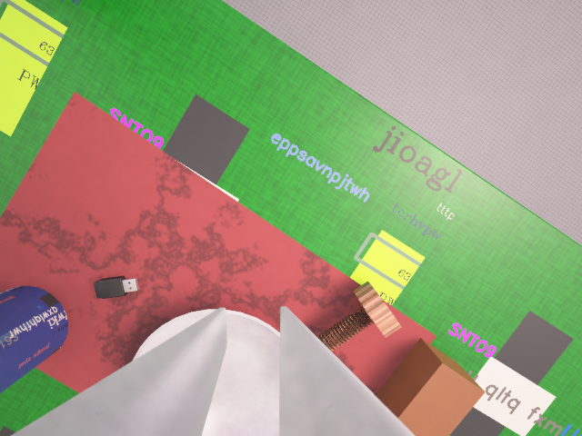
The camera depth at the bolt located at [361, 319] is 27cm.
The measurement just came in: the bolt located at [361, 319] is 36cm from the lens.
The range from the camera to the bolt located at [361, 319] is 36cm.
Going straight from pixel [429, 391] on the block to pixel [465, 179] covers 26cm.
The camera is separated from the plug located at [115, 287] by 38cm.
